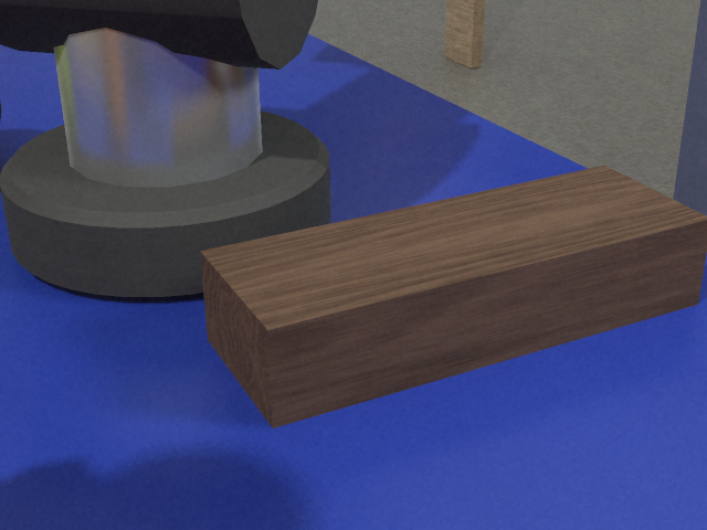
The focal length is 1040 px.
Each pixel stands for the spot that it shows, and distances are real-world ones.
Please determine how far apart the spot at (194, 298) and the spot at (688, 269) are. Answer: around 17.4 cm
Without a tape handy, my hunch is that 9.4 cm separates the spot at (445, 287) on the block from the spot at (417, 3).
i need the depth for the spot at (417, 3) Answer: around 425.8 cm
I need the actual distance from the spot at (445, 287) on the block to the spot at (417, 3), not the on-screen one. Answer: around 409.8 cm
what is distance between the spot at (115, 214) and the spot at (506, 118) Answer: around 266.5 cm
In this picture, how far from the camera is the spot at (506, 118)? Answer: around 294.3 cm
